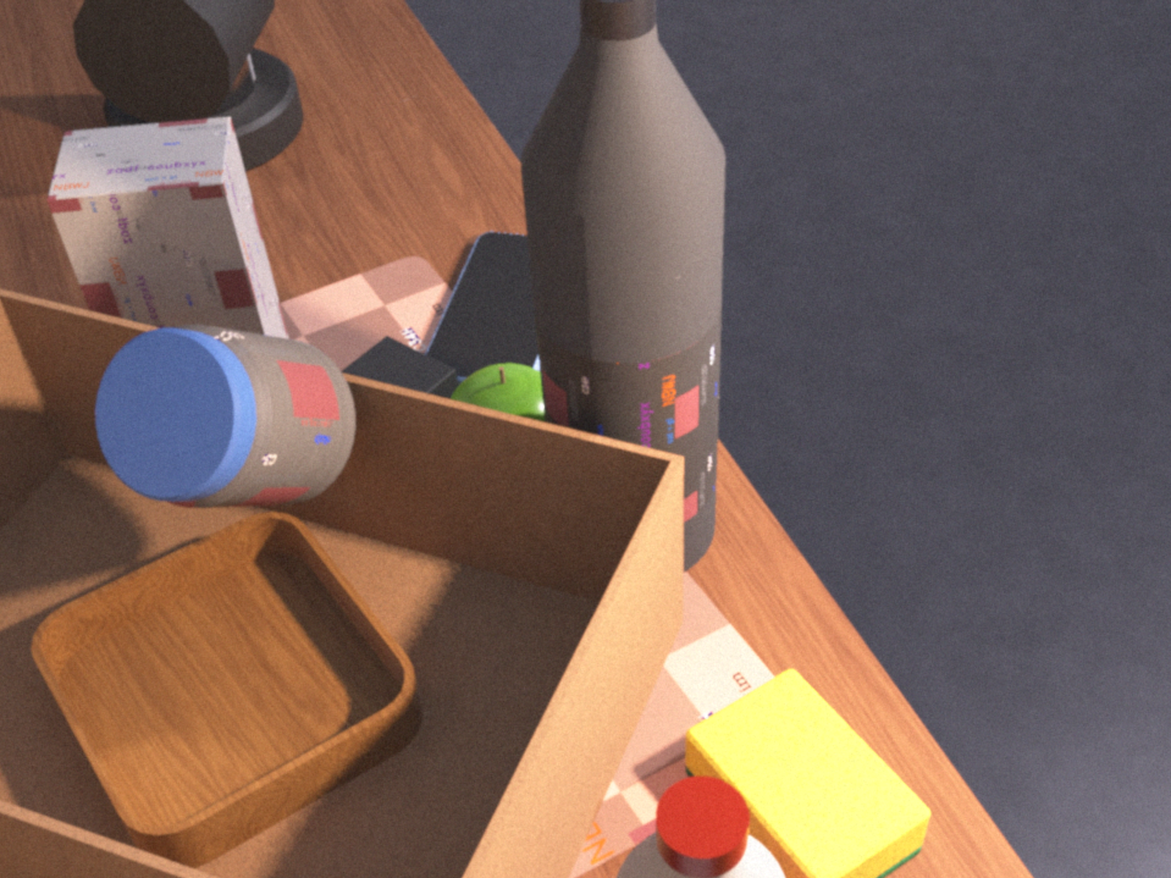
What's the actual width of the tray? Around 149 mm.
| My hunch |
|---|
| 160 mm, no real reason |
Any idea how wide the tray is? Around 149 mm.
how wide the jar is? Around 77 mm.
